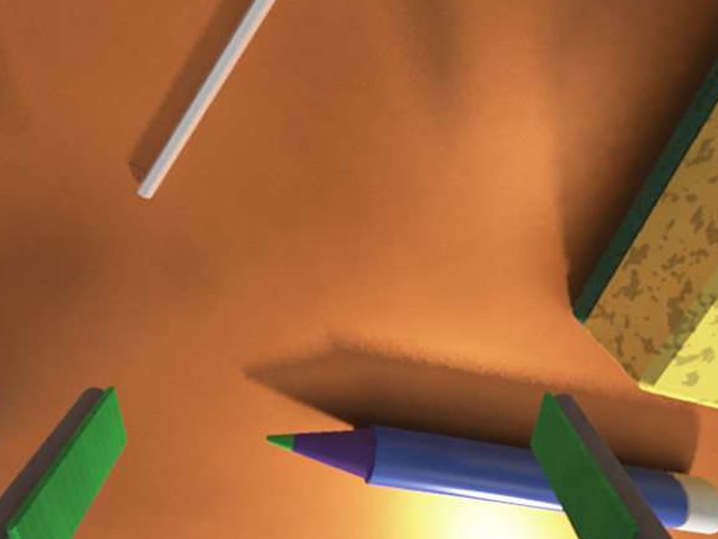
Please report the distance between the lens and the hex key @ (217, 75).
0.091 m
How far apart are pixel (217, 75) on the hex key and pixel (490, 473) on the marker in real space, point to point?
0.128 m
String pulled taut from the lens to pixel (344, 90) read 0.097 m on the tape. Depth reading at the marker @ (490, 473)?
0.13 m
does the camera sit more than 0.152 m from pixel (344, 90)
No
